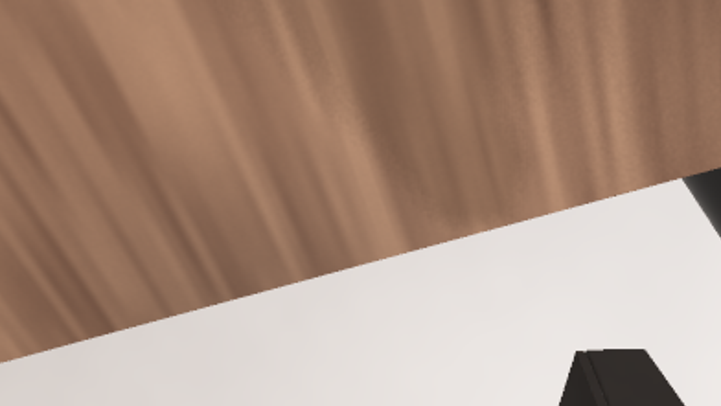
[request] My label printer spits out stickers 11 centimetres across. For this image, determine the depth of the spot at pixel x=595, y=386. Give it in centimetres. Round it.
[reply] 12 centimetres.
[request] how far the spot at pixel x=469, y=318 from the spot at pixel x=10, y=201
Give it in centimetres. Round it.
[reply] 99 centimetres.
